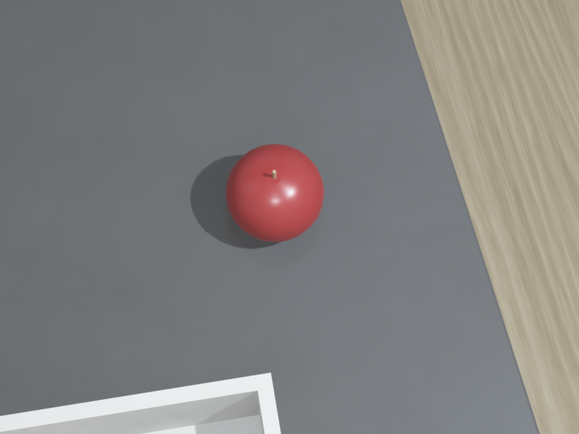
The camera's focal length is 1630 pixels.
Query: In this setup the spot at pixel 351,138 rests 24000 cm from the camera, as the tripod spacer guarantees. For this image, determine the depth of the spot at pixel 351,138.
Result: It looks closer to 119.9 cm, so I'd double-check that 24000 cm.
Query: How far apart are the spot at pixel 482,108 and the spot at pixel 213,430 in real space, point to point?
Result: Around 93.5 cm, point to point.
